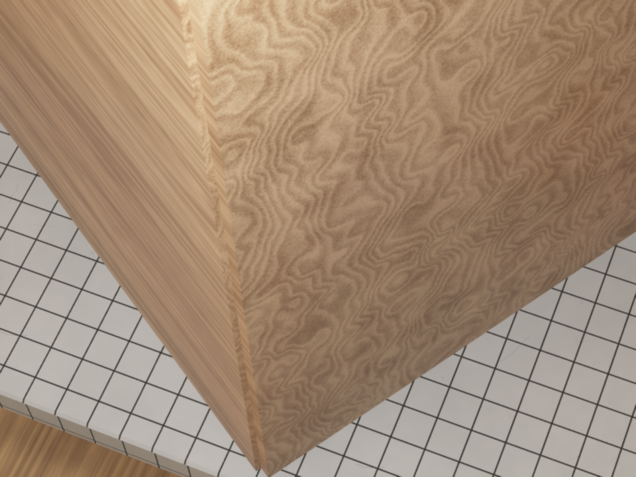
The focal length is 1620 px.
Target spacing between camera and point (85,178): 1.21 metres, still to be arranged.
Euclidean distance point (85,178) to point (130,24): 0.28 metres
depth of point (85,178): 0.88 metres
